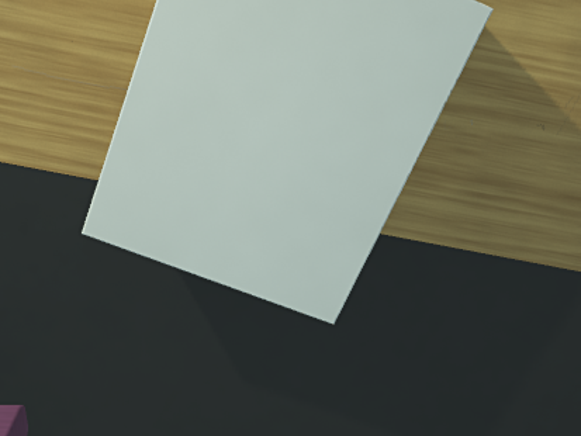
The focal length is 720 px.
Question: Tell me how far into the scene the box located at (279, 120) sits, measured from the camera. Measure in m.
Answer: 0.275

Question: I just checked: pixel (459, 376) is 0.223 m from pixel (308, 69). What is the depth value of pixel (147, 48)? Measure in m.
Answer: 0.264

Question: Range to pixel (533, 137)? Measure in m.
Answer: 0.356

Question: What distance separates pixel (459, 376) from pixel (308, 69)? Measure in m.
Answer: 0.223

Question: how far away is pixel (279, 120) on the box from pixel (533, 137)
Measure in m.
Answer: 0.147

